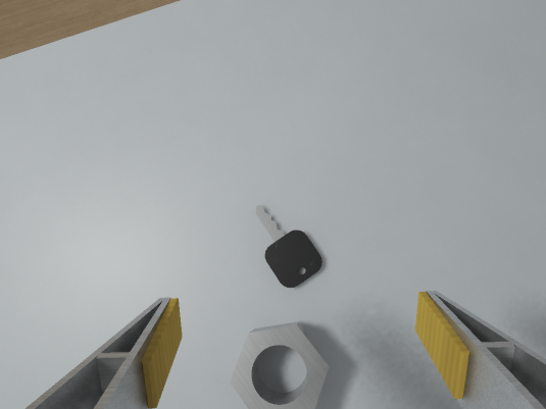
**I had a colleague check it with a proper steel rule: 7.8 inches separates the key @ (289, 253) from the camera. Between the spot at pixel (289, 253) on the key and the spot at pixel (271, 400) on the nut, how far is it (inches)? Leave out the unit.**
2.6

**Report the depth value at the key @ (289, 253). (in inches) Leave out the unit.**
7.8

